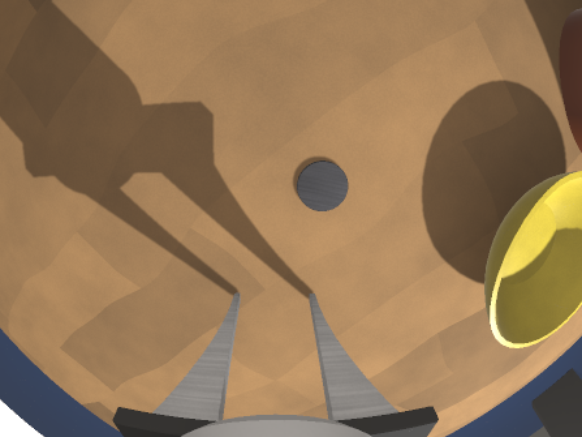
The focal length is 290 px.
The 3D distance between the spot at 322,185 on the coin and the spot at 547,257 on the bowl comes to 151 mm.
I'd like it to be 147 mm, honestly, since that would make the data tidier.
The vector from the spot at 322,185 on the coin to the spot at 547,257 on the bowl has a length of 151 mm.
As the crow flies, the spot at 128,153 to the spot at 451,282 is 173 mm.
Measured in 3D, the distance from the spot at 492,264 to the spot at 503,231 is 15 mm.
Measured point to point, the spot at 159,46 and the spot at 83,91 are 43 mm apart.
